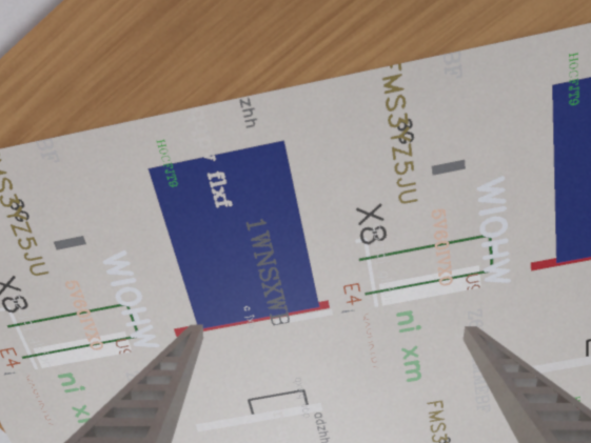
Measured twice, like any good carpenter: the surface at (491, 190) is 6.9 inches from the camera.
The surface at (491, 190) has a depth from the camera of 6.9 inches.
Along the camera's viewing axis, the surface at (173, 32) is 6.1 inches out.
